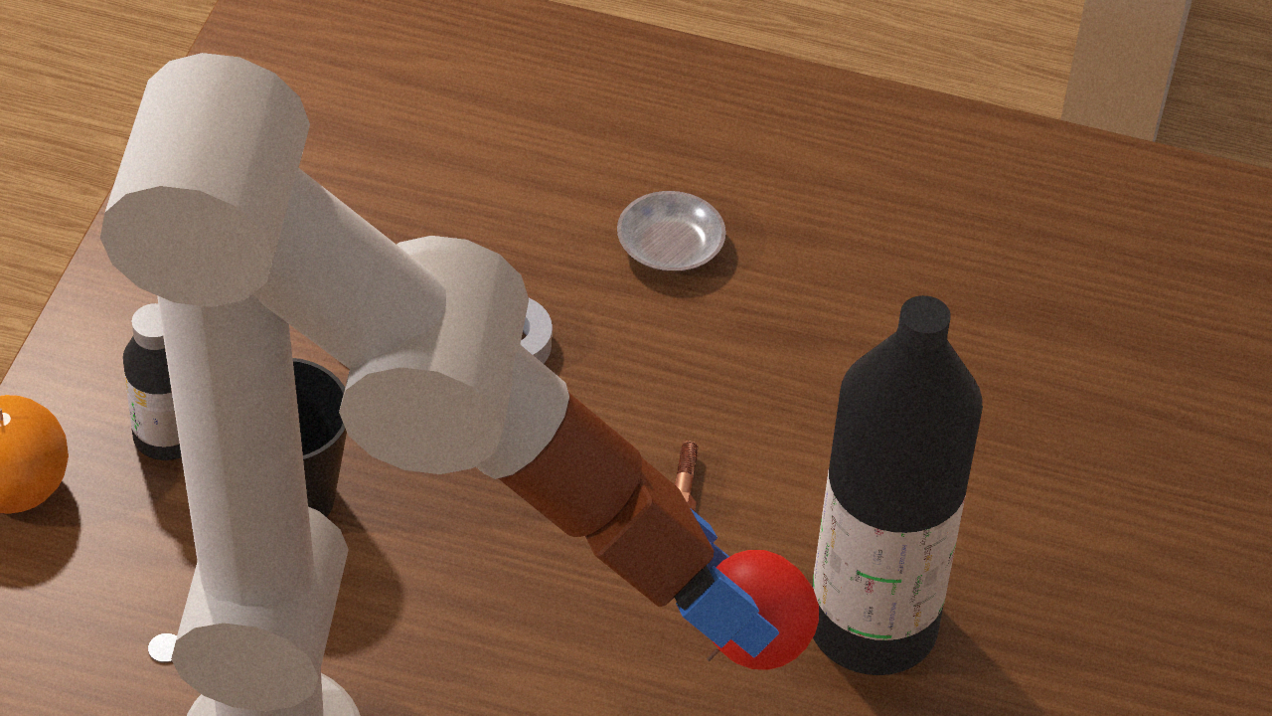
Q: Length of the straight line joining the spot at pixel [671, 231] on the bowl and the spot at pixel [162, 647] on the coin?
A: 1.7 ft
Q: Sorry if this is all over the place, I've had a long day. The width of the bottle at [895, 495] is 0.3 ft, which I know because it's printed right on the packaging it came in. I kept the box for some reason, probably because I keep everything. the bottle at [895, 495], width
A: 0.3 ft
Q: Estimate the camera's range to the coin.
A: 7.1 ft
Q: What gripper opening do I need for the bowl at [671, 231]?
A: 0.3 ft
